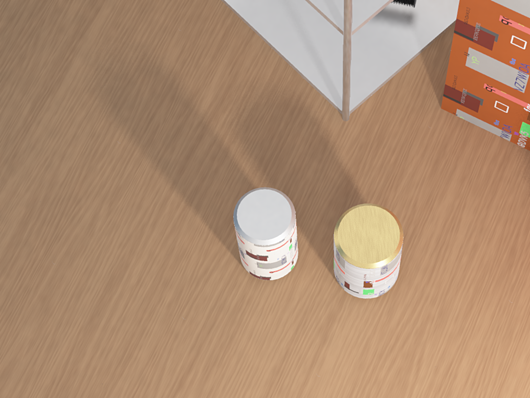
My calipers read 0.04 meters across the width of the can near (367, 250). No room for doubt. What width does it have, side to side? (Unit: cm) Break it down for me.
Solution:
Real size = 4.0 cm, as given
There's nothing to calculate: the width is 4.0 cm.
